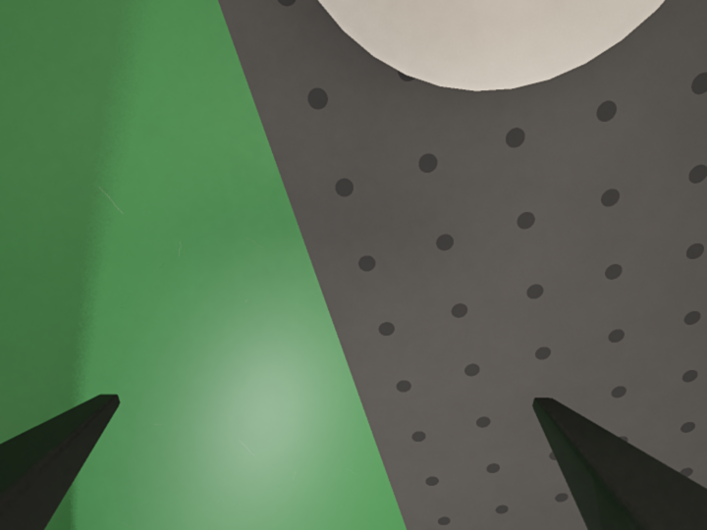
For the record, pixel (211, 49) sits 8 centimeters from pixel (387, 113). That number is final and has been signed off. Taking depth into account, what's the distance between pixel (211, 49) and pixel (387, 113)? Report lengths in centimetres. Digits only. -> 8
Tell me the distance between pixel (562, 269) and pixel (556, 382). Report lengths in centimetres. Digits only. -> 7
